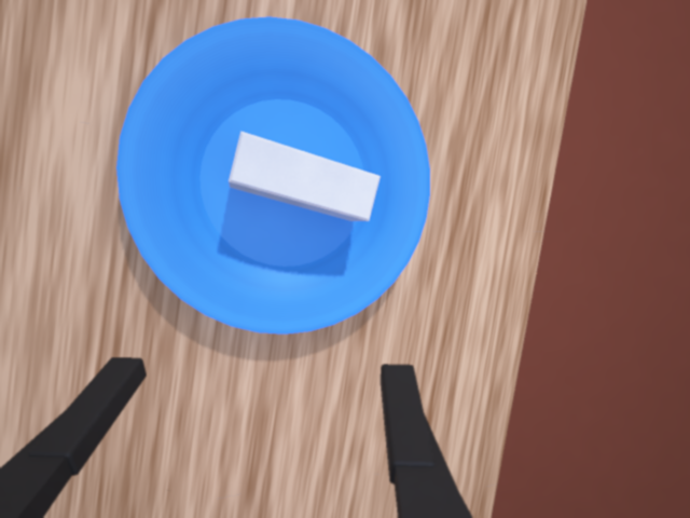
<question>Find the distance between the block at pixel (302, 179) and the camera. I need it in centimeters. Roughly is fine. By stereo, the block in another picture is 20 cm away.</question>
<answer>I'd say 19 cm.</answer>
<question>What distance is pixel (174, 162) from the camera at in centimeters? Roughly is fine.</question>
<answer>20 cm from the camera.</answer>
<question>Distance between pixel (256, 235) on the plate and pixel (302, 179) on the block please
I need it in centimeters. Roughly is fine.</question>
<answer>The distance is about 5 cm.</answer>
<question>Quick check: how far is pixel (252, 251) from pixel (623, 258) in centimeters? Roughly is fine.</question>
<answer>Looks like 139 cm.</answer>
